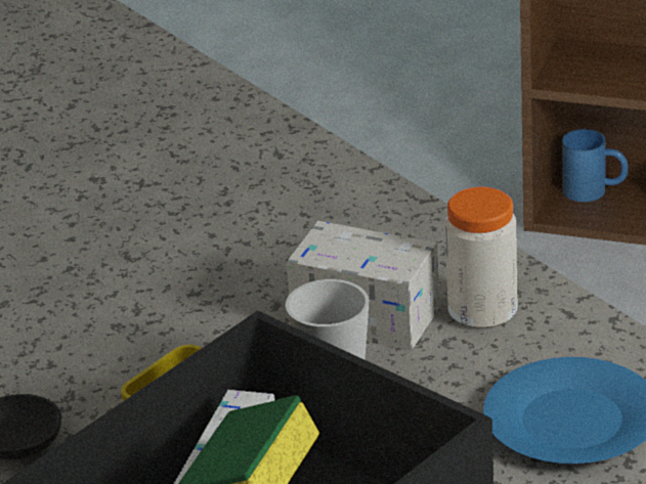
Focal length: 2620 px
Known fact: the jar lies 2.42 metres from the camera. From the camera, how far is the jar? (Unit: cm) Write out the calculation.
Distance from the camera ~ 242.0 cm (from the question)
No estimate is needed, so the answer is 242.0 cm.
